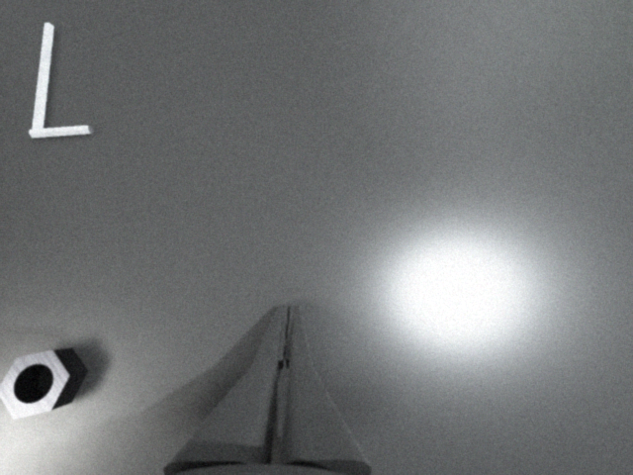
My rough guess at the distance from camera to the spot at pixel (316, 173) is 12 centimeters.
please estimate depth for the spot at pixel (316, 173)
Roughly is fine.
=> 14 centimeters.
